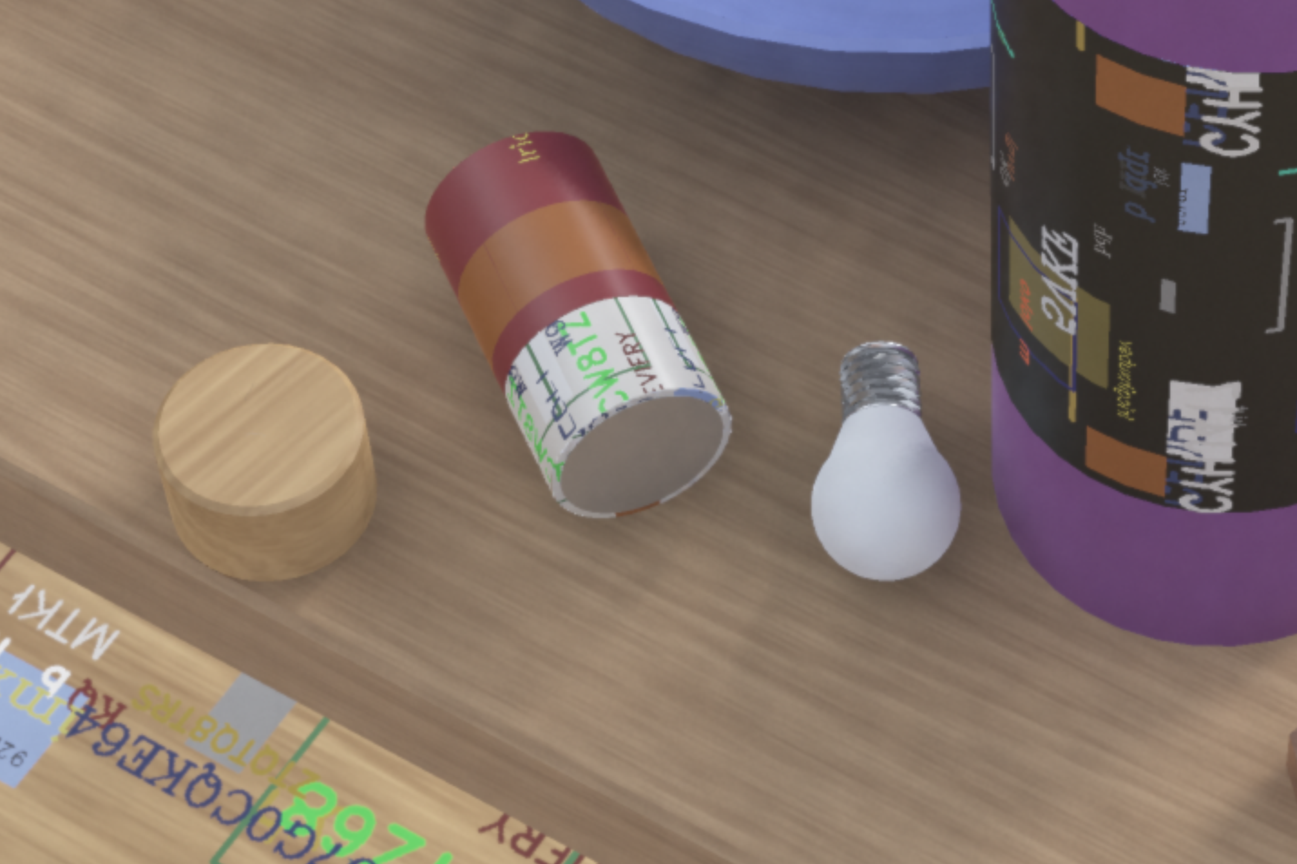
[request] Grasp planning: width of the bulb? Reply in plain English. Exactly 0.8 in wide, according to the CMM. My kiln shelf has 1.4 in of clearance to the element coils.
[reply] Based on your figure, 0.8 in.
